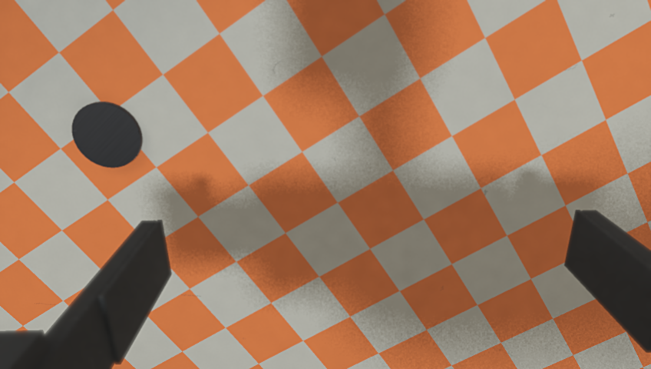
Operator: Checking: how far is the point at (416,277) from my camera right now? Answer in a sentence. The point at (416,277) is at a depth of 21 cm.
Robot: The camera is separated from the point at (416,277) by 21 cm.
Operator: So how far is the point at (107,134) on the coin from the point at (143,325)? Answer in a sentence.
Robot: From the point at (107,134) on the coin to the point at (143,325) it is 9.9 cm.
